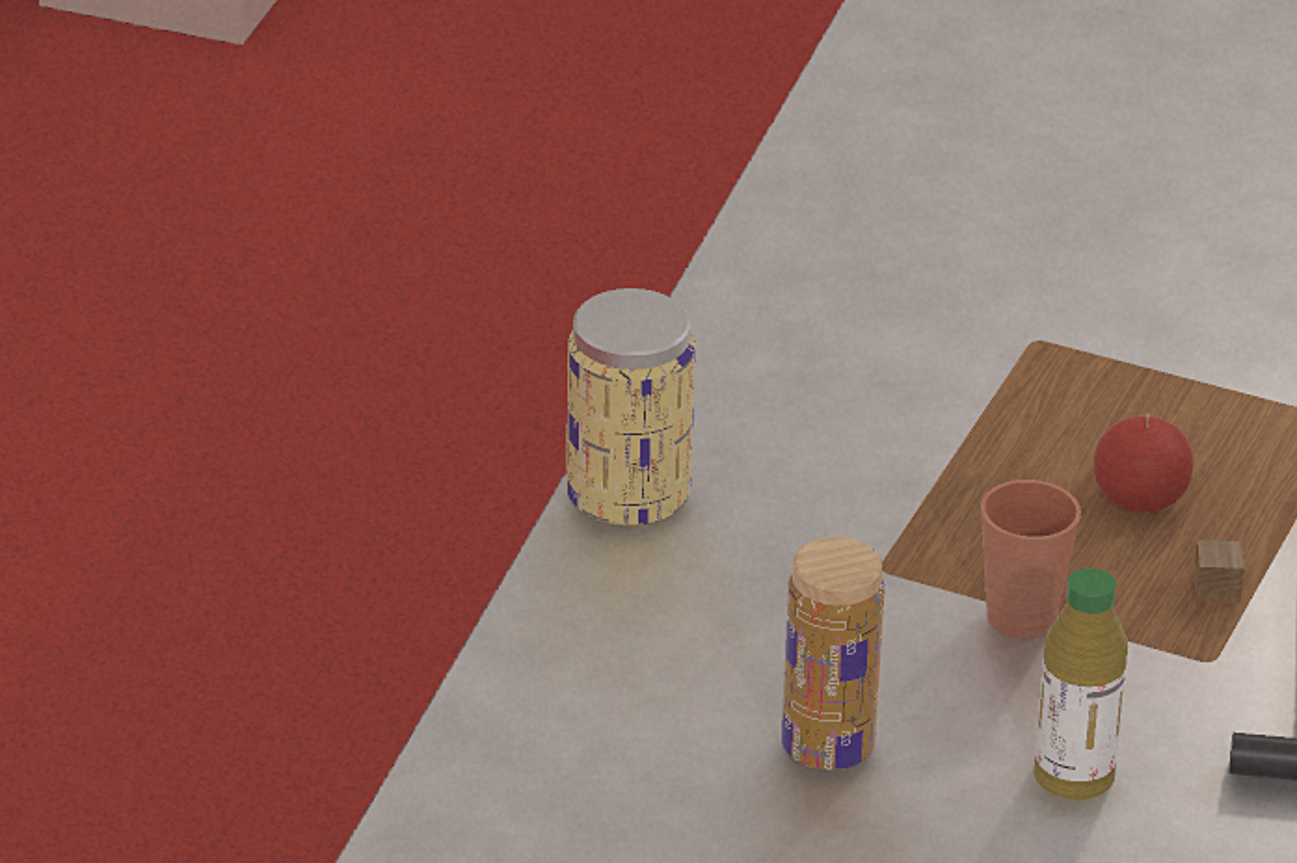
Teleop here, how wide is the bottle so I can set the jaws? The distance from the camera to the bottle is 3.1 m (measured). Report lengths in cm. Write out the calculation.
Distance = 310.0 cm (your figure)
Edges: (1043, 679), (1123, 687)
Span in pixels = √((1123 - 1043)² + (687 - 679)²) = 80 px
Focal length ≈ 4850 px
Real span = distance × span in pixels / focal length = 310.0 × 80 / 4850 = 5.1 cm
